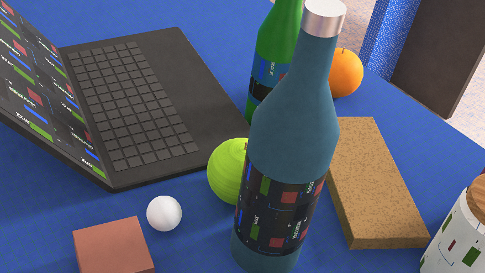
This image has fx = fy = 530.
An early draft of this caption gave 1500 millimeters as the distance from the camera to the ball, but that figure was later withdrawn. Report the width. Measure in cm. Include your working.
Distance from the camera: about 58.1 cm
Edges: (146, 213), (181, 213)
Size in pixels = 181 - 146 = 35 px
Physical size = distance from the camera * size in pixels / focal length = 58.1 * 35 / 530 = 3.8 cm
